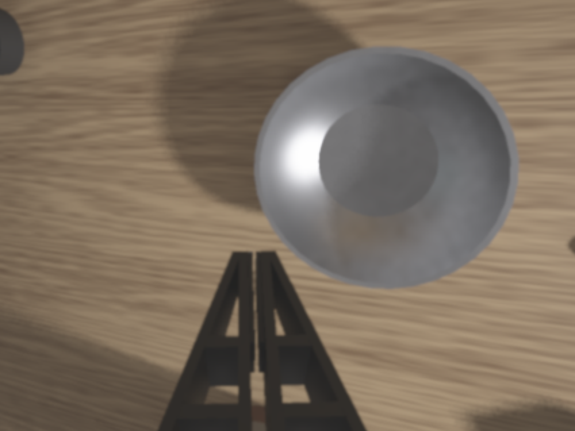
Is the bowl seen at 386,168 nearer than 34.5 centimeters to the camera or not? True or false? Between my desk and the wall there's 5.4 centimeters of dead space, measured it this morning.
true
